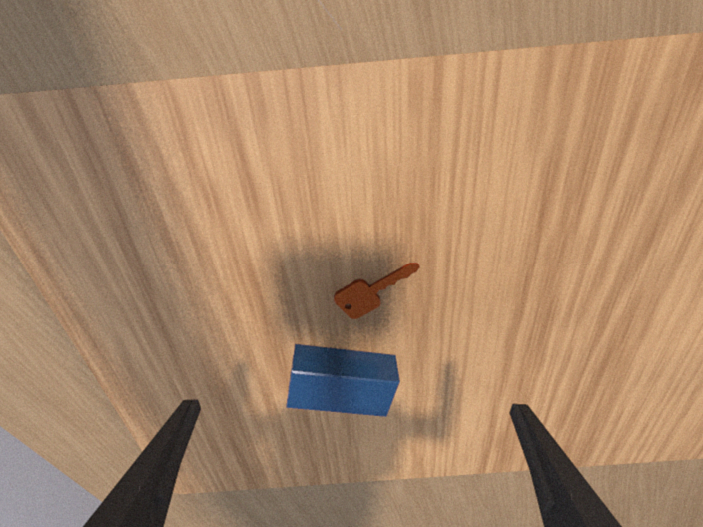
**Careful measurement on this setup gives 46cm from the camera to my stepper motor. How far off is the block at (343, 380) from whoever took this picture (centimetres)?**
about 21.5cm

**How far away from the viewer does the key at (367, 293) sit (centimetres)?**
about 20.6cm

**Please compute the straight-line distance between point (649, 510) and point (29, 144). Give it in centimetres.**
about 50.2cm

